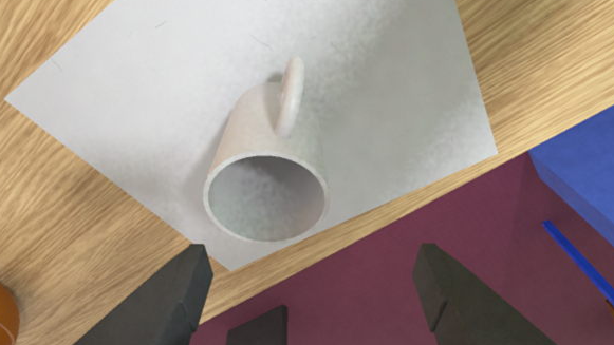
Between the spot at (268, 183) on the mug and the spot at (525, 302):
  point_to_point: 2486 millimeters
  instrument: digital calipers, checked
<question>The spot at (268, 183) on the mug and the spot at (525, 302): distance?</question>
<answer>2486 millimeters.</answer>
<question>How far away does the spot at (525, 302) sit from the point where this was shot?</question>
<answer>Approx. 2035 millimeters.</answer>
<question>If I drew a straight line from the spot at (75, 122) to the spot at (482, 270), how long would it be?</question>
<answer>Approx. 2075 millimeters.</answer>
